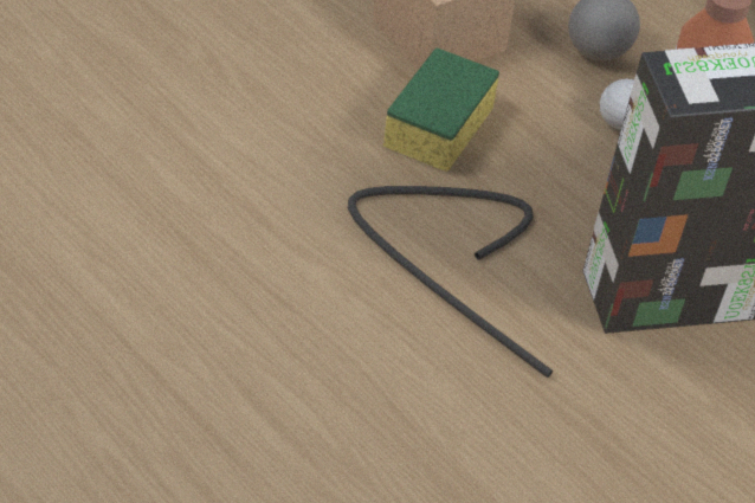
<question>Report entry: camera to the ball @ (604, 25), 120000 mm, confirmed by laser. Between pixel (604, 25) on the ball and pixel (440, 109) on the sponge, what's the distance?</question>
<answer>Estimated: 165 mm.</answer>
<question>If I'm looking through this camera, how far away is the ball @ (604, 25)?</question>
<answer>That 120000 mm doesn't fit this picture. I'd estimate 1222 mm.</answer>
